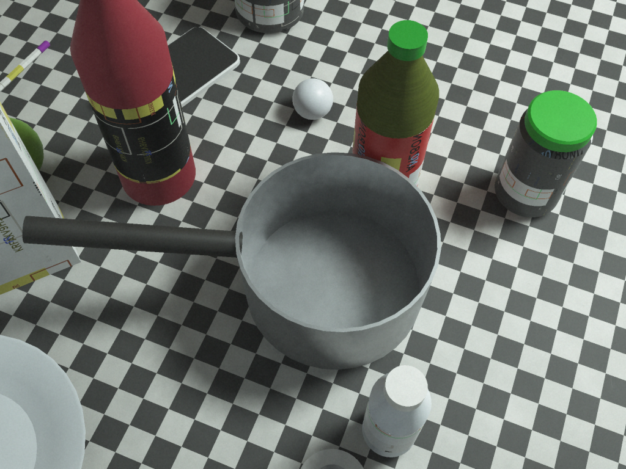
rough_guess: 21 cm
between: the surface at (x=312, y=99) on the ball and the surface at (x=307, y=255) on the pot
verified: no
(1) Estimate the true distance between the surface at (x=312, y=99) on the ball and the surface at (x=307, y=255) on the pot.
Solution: 16.7 cm
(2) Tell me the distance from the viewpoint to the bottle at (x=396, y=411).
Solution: 52.8 cm
